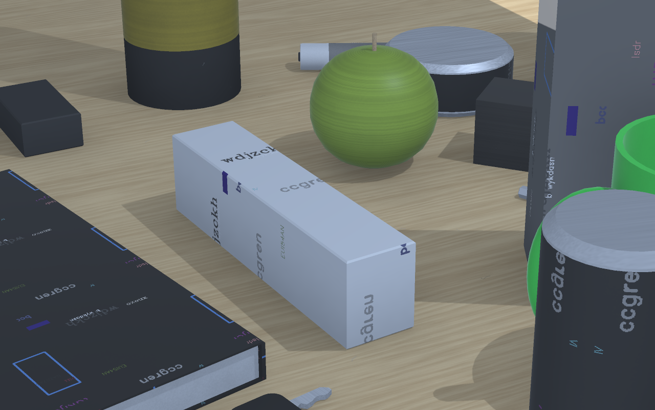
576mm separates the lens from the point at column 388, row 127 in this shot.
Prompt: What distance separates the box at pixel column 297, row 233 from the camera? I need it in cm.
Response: That's 48 centimeters.

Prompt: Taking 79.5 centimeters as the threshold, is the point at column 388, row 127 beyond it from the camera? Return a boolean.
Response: False

